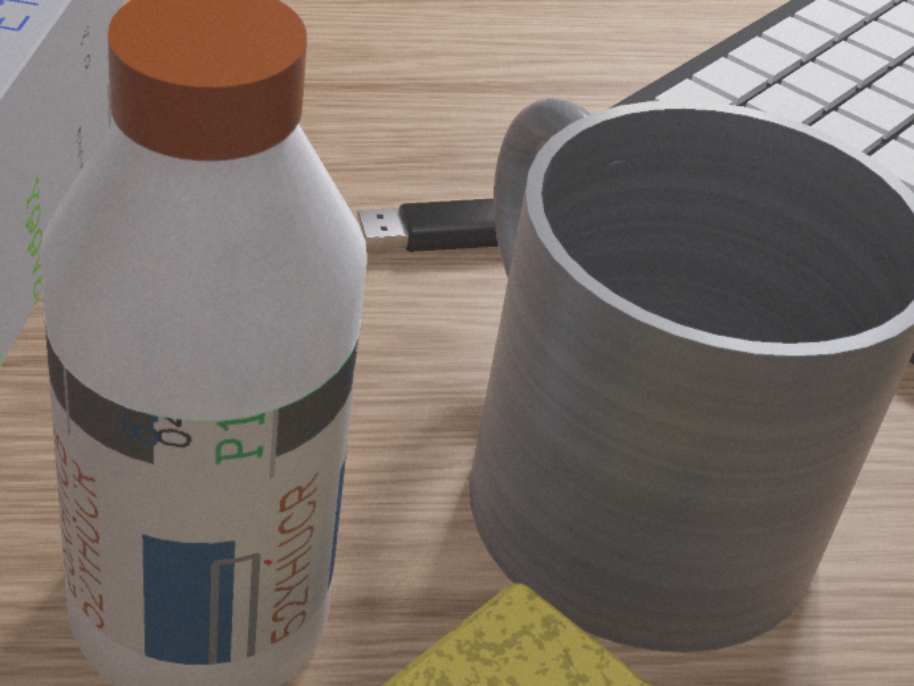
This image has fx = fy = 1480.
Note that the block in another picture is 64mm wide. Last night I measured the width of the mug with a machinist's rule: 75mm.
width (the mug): 75mm
